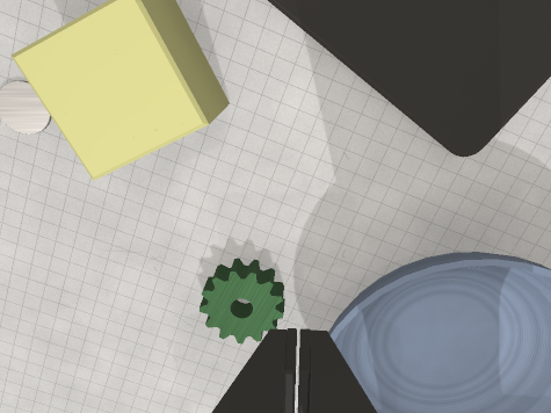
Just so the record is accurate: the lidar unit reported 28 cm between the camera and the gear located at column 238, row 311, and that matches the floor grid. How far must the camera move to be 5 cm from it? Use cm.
23

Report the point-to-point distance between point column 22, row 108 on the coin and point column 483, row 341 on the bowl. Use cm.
28.7

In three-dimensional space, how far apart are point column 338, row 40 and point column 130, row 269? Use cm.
17.3

